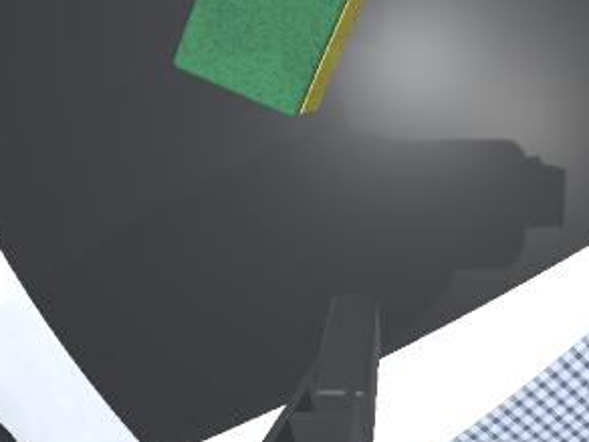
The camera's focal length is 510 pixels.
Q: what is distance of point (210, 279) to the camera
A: Roughly 28 centimeters
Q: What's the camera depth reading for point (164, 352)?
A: Roughly 31 centimeters
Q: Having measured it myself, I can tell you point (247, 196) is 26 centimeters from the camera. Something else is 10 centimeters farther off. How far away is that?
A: 36 centimeters
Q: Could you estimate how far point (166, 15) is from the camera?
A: Roughly 25 centimeters
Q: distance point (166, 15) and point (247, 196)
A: Roughly 10 centimeters
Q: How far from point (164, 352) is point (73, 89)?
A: Roughly 16 centimeters
